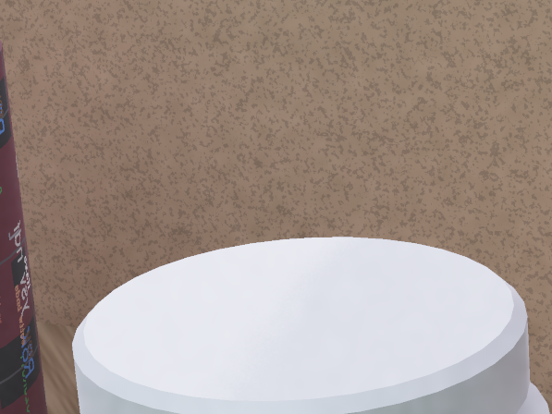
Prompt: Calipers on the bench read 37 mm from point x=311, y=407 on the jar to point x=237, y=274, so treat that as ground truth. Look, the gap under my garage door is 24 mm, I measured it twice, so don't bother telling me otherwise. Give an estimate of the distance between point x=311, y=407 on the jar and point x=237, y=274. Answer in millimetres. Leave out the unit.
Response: 37

